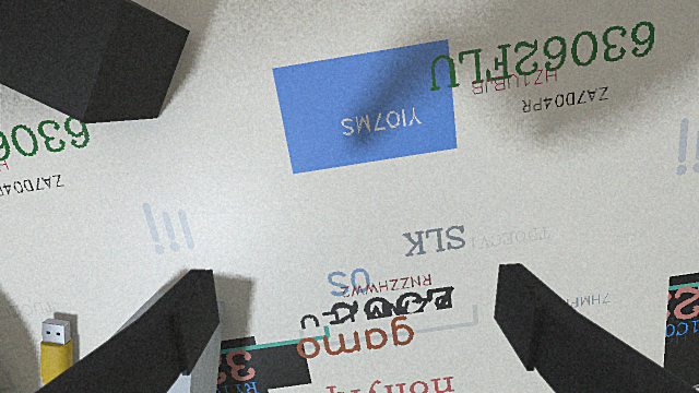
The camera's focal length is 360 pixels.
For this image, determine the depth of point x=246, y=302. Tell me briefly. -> Seen from the camera, point x=246, y=302 lies at a depth of 7.9 inches.
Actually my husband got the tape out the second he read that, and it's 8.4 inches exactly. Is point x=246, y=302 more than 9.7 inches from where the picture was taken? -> no
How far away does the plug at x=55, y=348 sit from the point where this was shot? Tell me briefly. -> The plug at x=55, y=348 has a depth from the camera of 8.2 inches.
